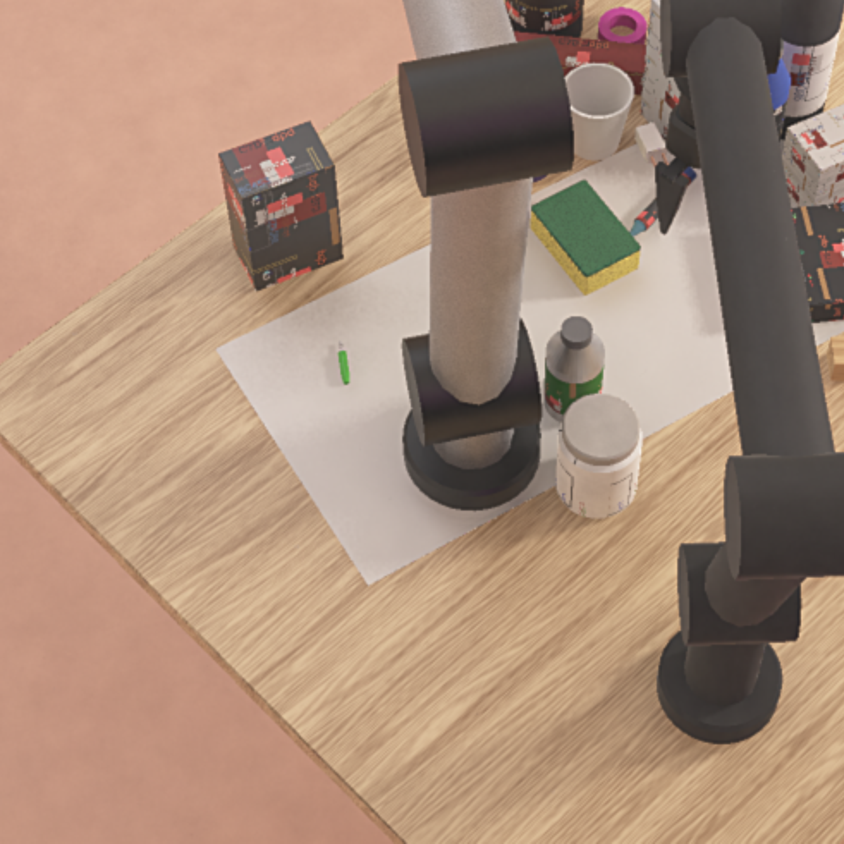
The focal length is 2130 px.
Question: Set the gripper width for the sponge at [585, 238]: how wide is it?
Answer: 0.08 m.

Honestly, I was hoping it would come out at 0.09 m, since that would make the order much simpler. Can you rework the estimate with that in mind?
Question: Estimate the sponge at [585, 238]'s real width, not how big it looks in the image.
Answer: 0.08 m.

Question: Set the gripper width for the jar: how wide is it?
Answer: 0.07 m.

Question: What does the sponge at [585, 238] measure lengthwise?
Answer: 0.11 m.

